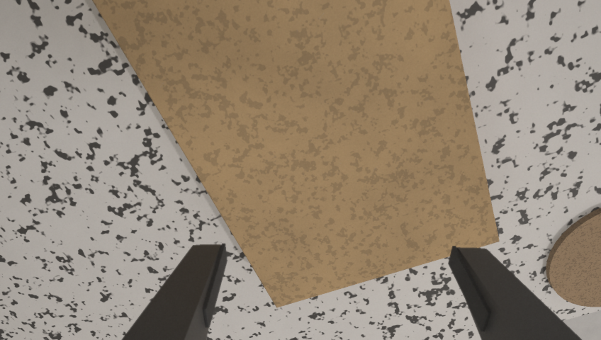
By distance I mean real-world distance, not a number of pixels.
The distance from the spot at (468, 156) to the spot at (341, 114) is 68 mm.
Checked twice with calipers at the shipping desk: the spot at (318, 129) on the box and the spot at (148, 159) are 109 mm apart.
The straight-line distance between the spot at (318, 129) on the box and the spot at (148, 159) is 109 mm.
